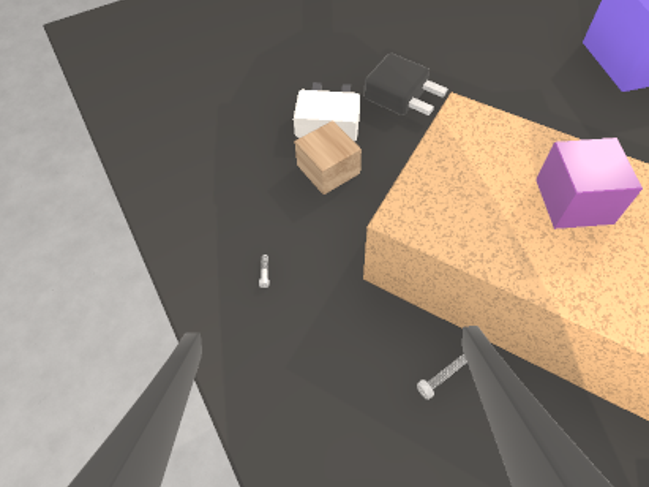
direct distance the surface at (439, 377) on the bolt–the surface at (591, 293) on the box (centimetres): 8.7
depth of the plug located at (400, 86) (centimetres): 37
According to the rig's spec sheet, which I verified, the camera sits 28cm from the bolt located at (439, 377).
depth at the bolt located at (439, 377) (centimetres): 28
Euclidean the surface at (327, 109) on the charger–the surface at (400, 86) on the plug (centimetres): 5.8
